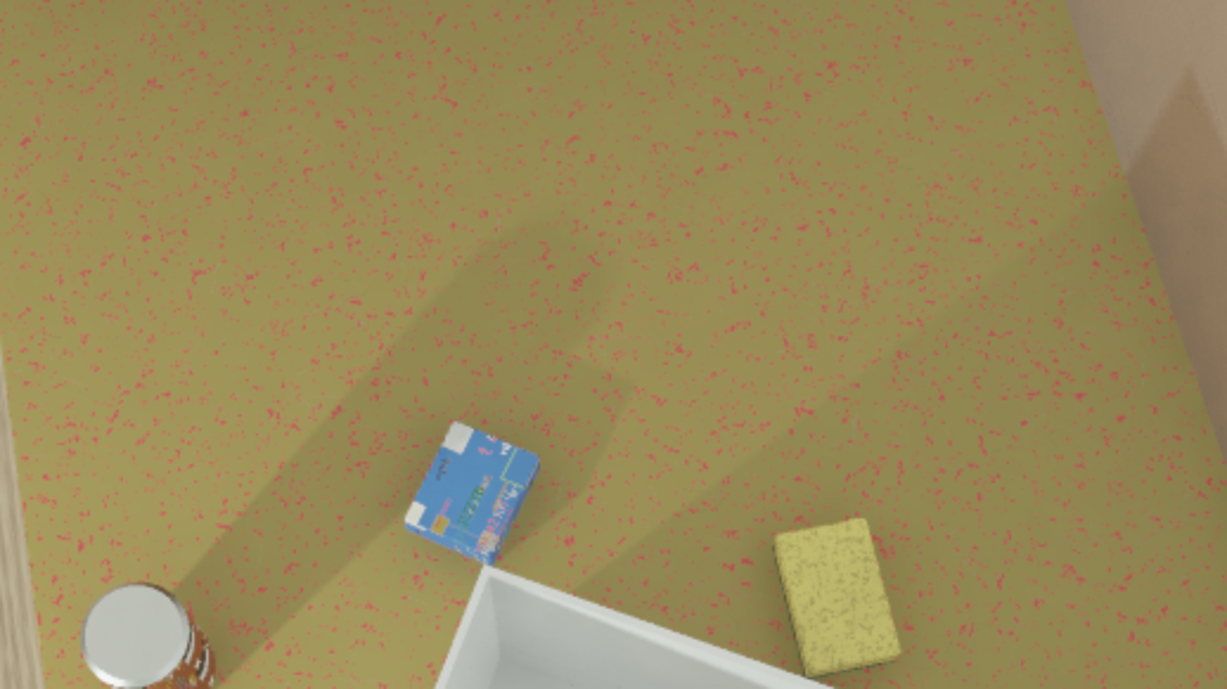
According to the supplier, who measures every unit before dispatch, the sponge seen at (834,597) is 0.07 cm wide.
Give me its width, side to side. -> 0.07 cm can't be right. It looks like about 0.07m.
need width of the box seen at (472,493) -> 0.07m
